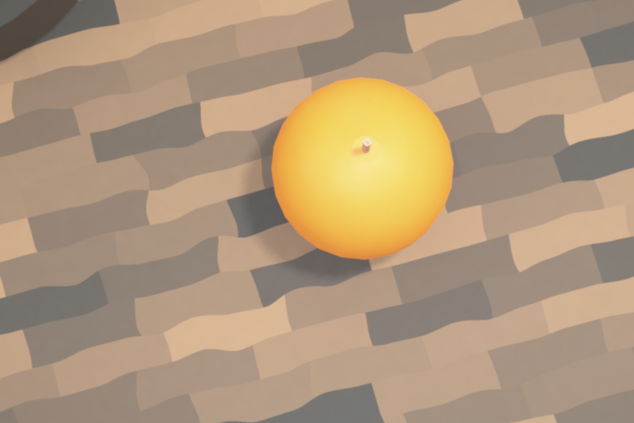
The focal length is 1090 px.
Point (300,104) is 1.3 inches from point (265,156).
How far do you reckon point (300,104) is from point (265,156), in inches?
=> 1.3 inches
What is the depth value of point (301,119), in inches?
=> approx. 10.7 inches
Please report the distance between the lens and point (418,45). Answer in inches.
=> approx. 12.3 inches
